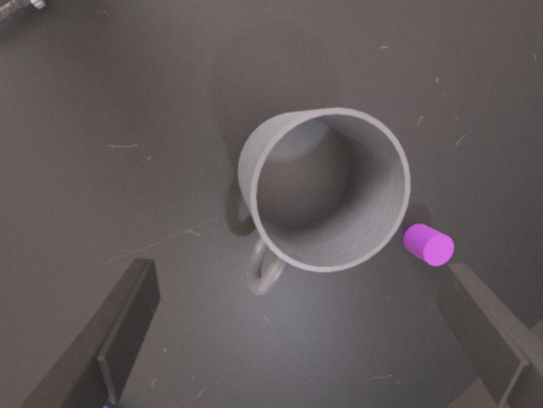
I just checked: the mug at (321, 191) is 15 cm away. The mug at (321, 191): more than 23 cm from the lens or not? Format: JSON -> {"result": false}
